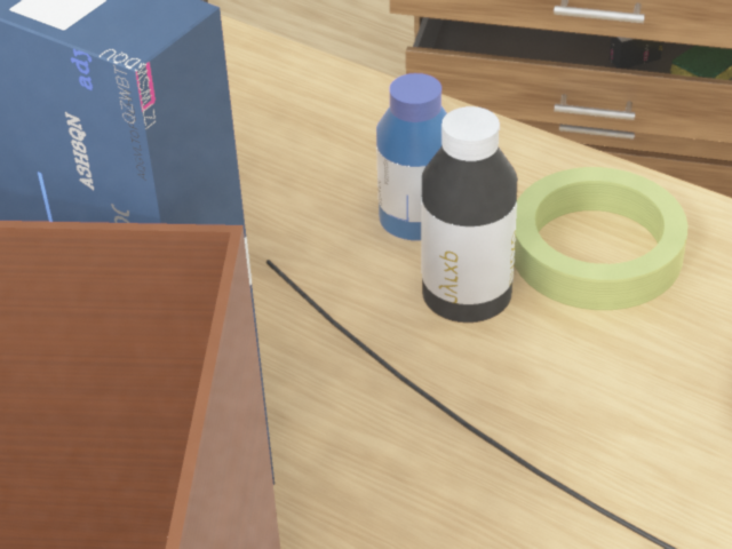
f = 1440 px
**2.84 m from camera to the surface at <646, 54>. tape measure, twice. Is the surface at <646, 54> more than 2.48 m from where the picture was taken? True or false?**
True.

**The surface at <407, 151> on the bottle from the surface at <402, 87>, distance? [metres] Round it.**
0.05 m.

